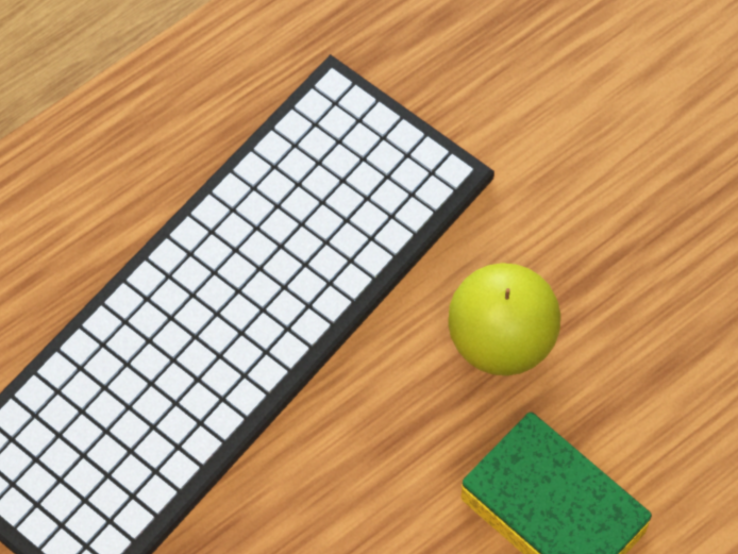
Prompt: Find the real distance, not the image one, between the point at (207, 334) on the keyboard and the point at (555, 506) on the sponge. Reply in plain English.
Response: It comes to 22.5 cm.

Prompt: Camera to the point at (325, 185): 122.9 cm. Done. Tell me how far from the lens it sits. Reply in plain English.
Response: The camera is 122.9 cm from the point at (325, 185).

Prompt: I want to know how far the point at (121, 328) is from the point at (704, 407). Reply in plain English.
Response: Straight line: 34.1 cm.

